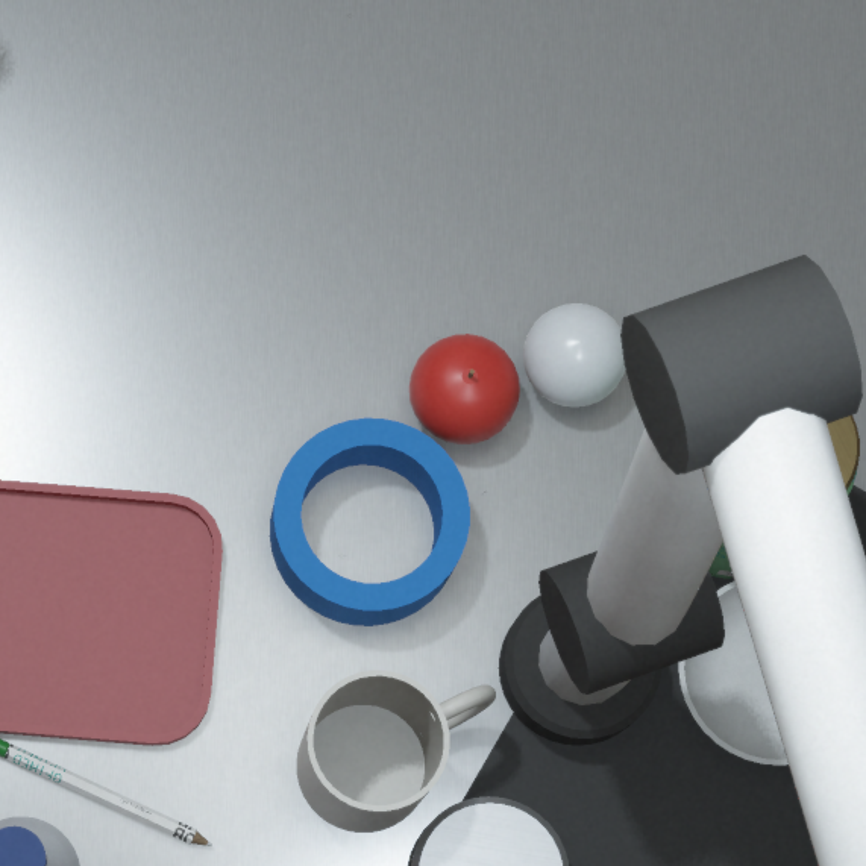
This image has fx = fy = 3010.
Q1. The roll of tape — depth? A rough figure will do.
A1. 5 feet

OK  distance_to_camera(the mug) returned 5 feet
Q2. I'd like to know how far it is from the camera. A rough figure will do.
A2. 5 feet

